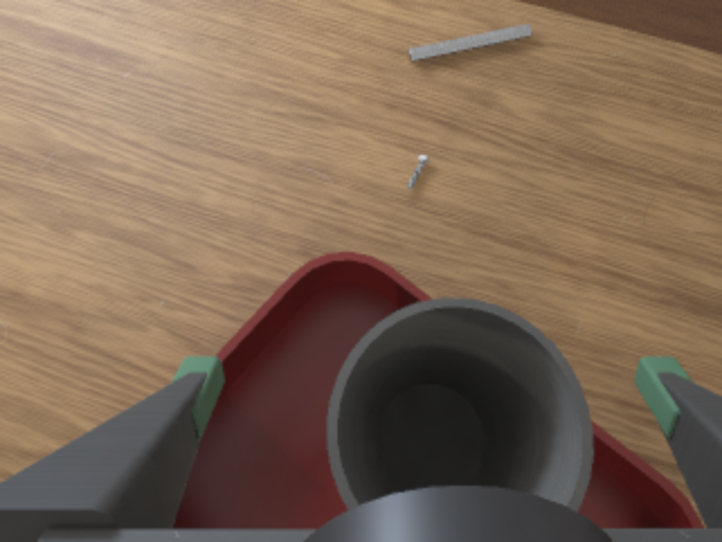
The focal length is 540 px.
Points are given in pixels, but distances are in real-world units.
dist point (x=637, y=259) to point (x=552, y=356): 14 centimeters
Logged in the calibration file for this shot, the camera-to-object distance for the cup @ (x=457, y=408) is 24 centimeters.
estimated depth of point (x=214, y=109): 31 centimeters
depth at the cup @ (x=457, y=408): 24 centimeters
